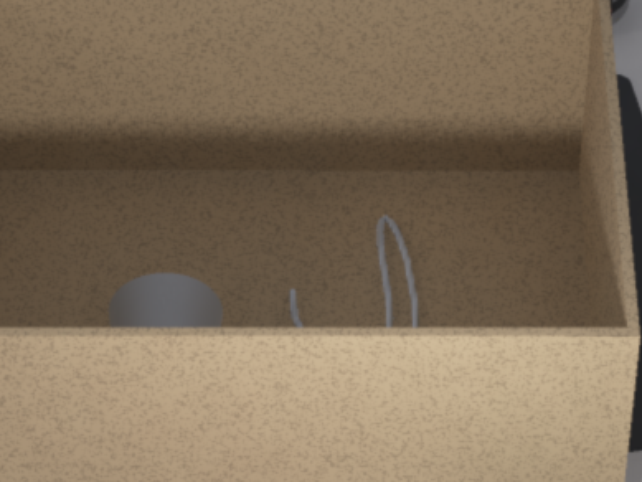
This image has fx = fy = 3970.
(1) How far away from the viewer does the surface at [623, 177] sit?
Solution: 2.23 m
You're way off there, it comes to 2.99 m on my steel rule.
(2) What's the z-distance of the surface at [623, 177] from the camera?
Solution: 2.99 m
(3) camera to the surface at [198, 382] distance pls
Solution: 2.91 m
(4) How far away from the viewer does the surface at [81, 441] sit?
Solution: 2.95 m
